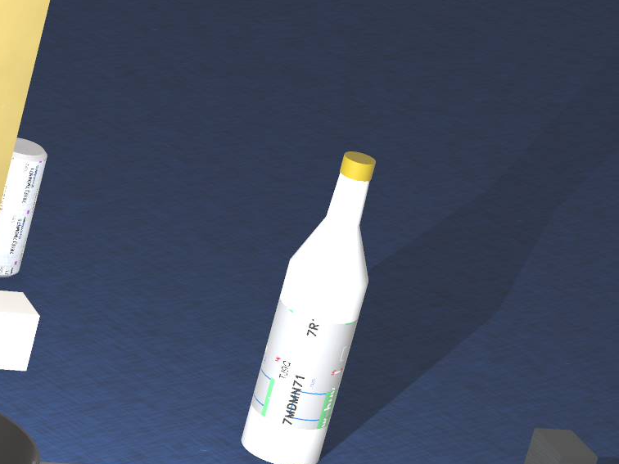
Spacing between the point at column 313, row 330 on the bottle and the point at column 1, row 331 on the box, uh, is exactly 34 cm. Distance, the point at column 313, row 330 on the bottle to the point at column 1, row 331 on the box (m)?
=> 0.34
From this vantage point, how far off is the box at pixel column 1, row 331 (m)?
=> 4.13
